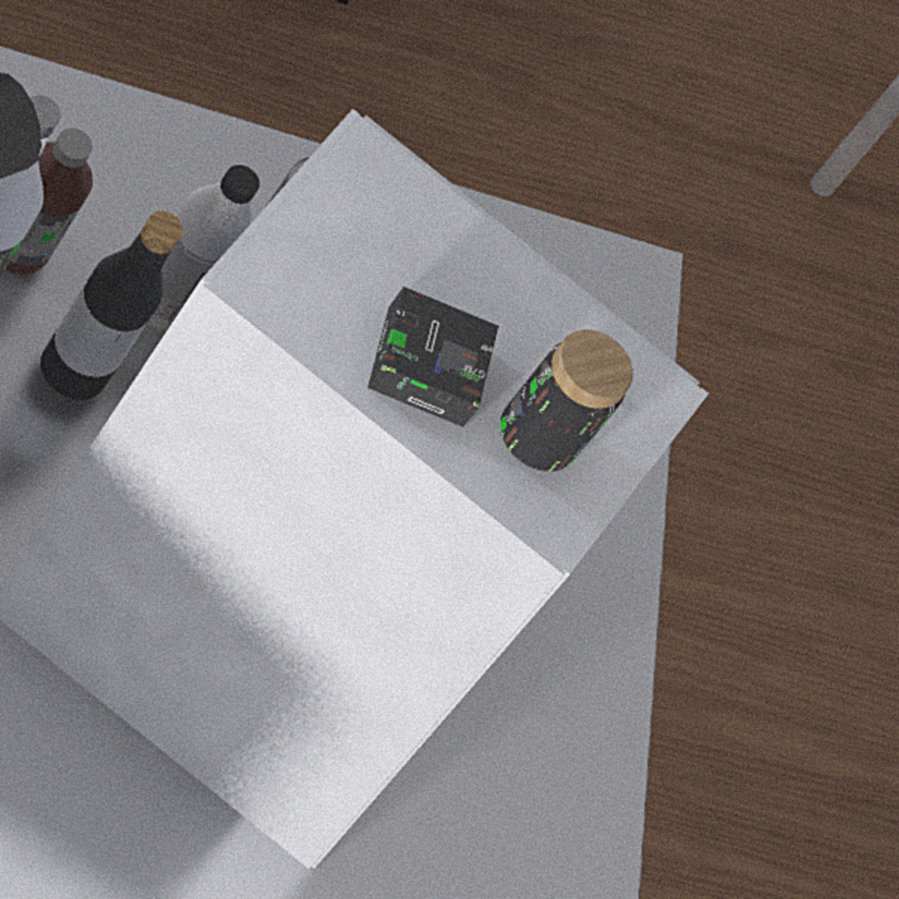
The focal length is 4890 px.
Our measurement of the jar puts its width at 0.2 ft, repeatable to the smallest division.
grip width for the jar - 0.2 ft
